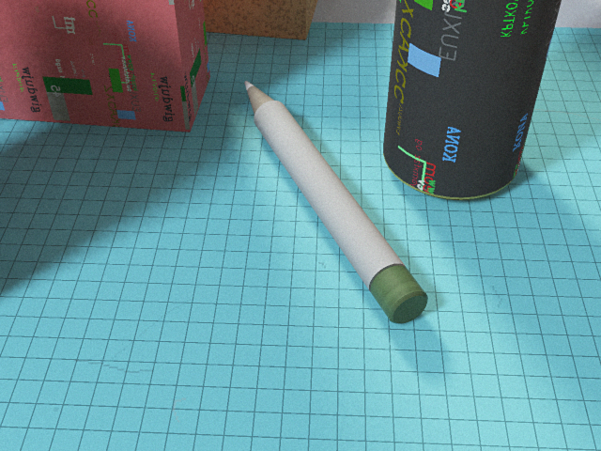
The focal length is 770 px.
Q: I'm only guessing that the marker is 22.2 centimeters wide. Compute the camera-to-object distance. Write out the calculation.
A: Physical span: about 1.4 cm
Endpoints: (315, 211), (345, 188)
Span in the image = sqrt((345 - 315)^2 + (211 - 188)^2) = 38 px
Depth = focal length * physical span / span in the image = 770 * 1.4 / 38 = 28.4 cm
